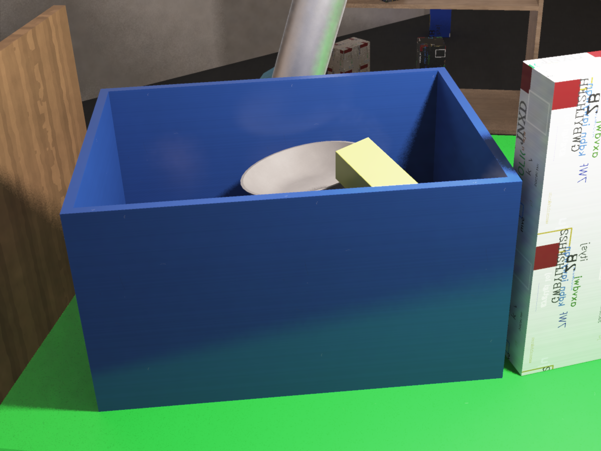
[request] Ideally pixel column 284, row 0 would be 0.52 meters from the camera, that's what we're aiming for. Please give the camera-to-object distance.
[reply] 3.615 meters
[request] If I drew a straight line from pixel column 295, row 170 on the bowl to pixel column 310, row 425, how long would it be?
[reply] 0.317 meters
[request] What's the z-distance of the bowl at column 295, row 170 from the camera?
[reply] 1.011 meters
